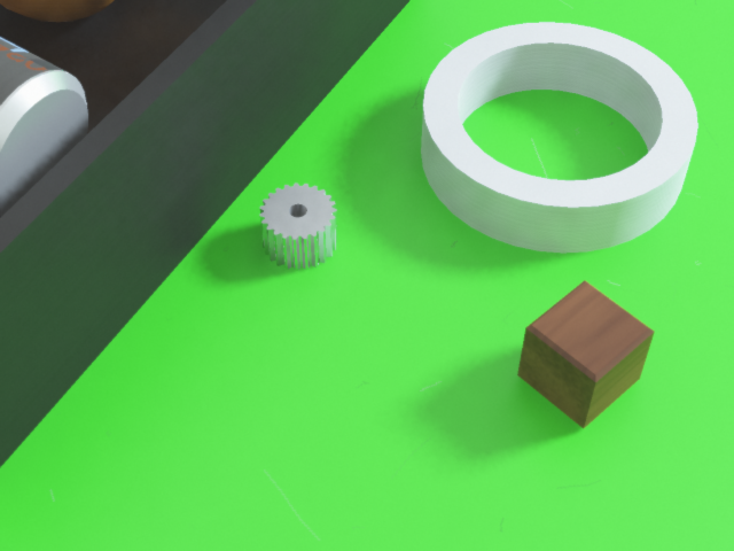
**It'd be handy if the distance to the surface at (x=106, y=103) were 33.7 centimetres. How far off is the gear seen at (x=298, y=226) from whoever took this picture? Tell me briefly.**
Maybe 40.6 centimetres.

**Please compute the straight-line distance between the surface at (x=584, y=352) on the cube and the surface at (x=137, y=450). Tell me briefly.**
Roughly 14.3 centimetres in a straight line.

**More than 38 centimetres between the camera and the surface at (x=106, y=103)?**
Yes.

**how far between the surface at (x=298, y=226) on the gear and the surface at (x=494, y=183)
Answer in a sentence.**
The distance is about 7 centimetres.

